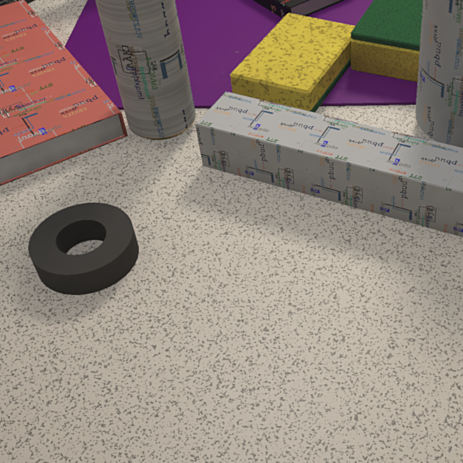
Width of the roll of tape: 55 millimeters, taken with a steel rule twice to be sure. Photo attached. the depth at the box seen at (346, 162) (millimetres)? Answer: 430 millimeters from the camera.
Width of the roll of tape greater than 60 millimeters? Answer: No
